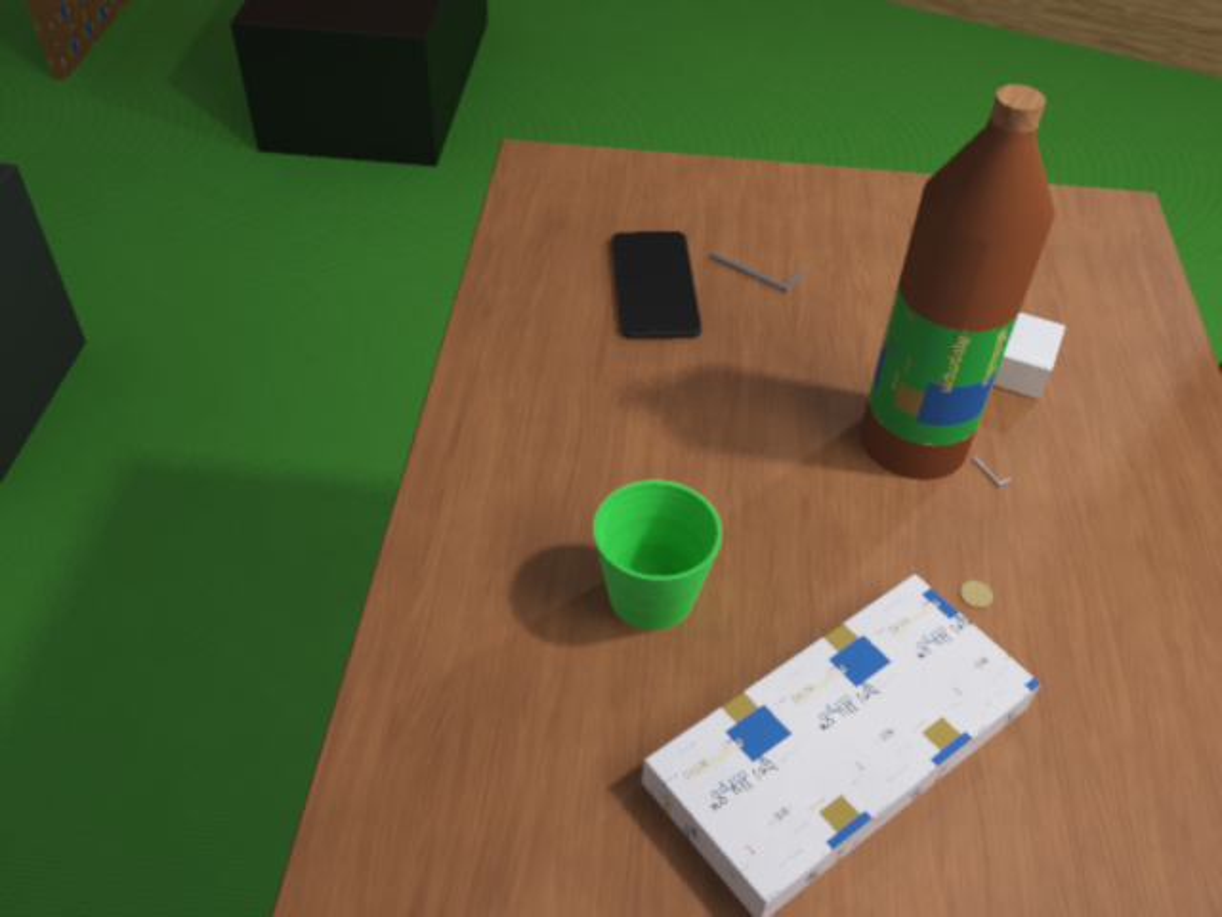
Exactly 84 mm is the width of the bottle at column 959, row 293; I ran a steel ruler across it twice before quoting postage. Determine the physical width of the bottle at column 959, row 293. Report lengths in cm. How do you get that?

Actual size ≈ 8.4 cm (as stated)
Answer: 8.4 cm
